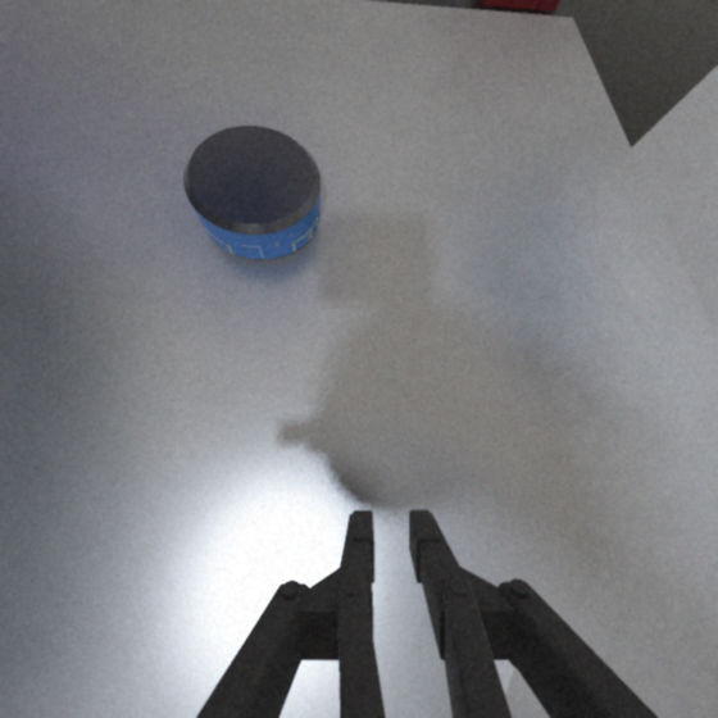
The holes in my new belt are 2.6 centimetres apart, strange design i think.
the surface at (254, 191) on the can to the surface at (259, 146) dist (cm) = 3.6
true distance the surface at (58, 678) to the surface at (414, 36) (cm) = 52.9
